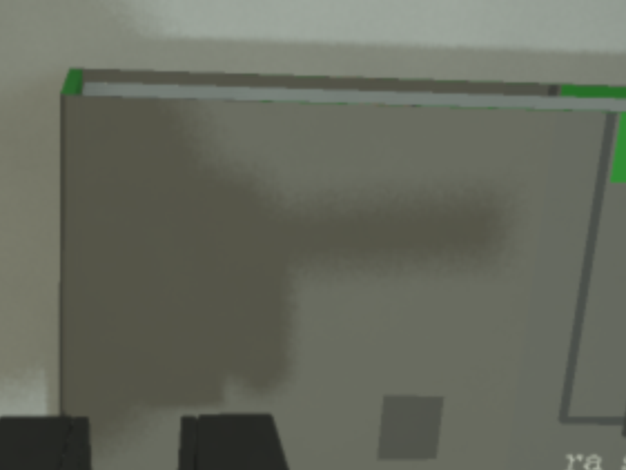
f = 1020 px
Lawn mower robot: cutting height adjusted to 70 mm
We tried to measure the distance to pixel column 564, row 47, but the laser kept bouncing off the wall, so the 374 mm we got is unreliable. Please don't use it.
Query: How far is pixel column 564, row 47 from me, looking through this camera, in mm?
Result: About 169 mm.
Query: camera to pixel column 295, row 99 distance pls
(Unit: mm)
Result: About 154 mm.
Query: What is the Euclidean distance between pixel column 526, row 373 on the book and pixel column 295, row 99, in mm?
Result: About 55 mm.
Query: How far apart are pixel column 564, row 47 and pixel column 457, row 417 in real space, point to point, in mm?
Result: About 62 mm.
